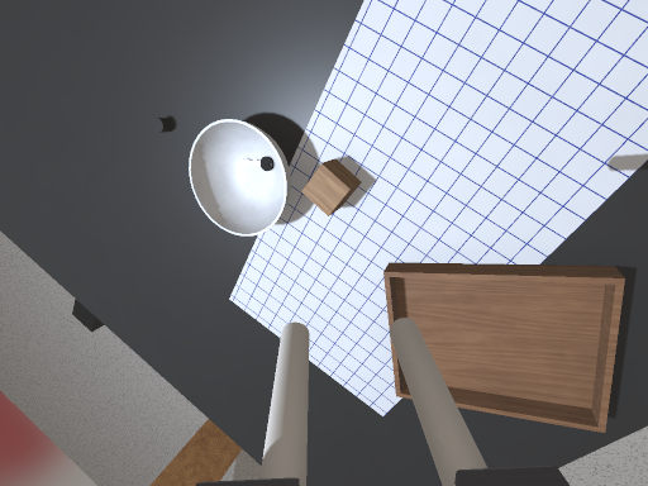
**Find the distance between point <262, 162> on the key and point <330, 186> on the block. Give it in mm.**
112

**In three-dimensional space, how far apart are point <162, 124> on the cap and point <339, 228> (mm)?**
274

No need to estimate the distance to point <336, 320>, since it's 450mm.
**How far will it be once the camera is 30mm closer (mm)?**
420

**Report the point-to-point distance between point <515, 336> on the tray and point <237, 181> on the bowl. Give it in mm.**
361

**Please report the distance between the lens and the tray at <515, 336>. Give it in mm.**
362

